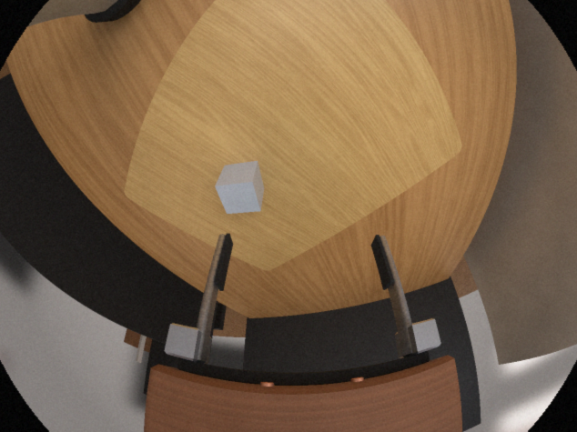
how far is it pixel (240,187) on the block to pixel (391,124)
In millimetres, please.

170

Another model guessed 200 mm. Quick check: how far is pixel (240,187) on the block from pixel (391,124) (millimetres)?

170

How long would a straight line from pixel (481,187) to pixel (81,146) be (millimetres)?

651

